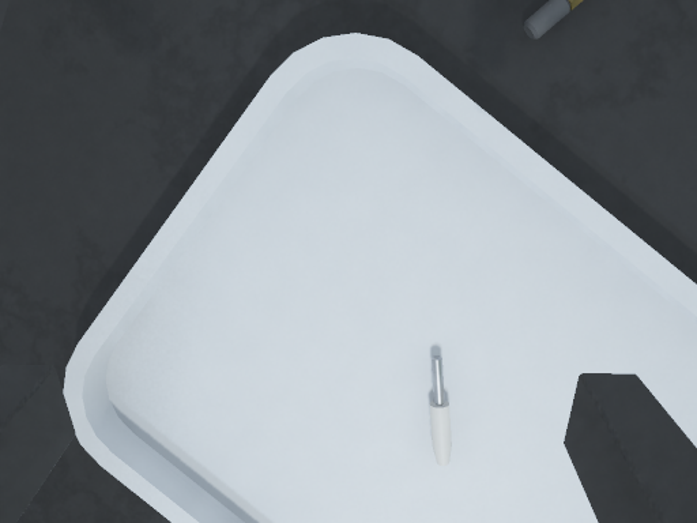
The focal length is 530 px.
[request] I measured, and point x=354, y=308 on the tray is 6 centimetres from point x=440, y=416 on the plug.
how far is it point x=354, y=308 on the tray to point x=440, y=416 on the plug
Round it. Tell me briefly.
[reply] Straight line: 6 centimetres.
